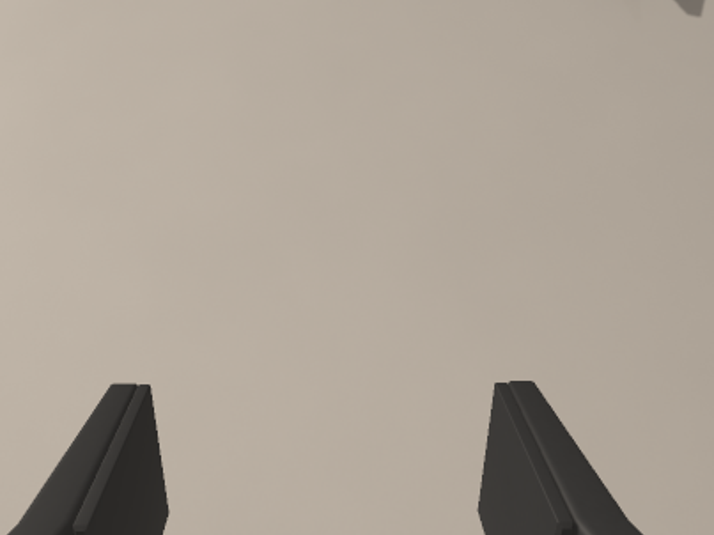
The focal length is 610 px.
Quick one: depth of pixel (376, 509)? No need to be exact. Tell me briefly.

Looks like 13 cm.

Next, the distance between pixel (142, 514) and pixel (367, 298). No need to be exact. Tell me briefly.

About 8 cm, straight-line.

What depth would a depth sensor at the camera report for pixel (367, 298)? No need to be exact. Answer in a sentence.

Its depth is about 15 cm.

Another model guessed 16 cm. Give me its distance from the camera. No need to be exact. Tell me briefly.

About 15 cm.

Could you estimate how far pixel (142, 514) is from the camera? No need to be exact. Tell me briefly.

8 cm, roughly.

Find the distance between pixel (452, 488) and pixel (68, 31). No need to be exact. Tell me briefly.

Around 18 cm.

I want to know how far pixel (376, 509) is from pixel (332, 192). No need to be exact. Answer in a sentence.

That's roughly 8 cm.

